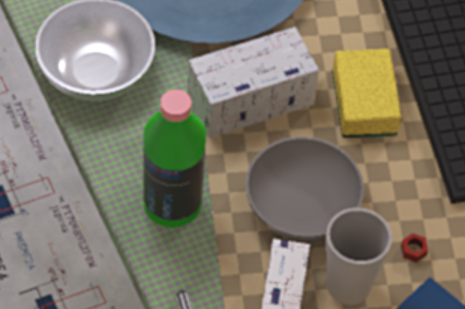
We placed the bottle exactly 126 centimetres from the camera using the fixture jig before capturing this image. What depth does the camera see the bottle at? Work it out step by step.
Distance from the camera ≈ 126.0 cm (from the question)
There's nothing to calculate: the depth is 126.0 cm.
